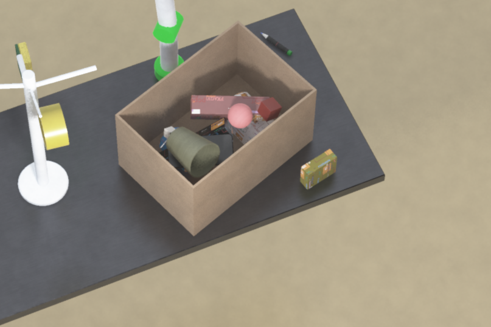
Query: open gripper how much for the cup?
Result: Around 0.08 m.
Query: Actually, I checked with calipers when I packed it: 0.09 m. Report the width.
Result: 0.09 m.
